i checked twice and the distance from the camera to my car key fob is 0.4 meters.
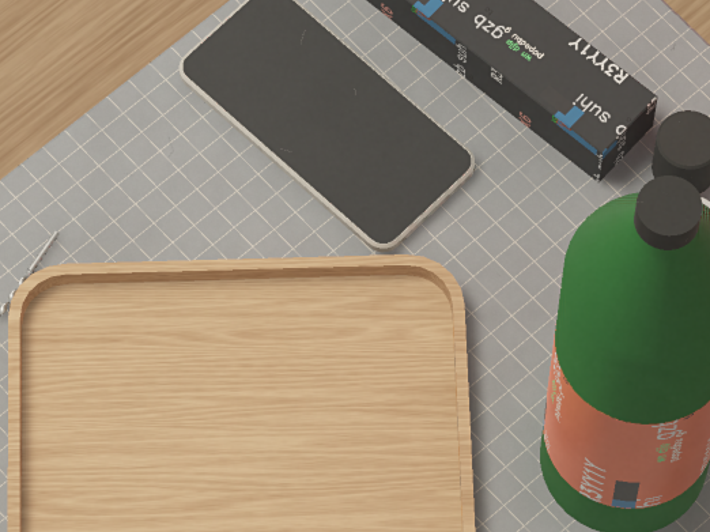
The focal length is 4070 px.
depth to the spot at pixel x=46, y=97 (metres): 3.1
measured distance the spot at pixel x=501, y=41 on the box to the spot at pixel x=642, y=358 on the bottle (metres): 0.33
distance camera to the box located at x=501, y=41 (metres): 2.18
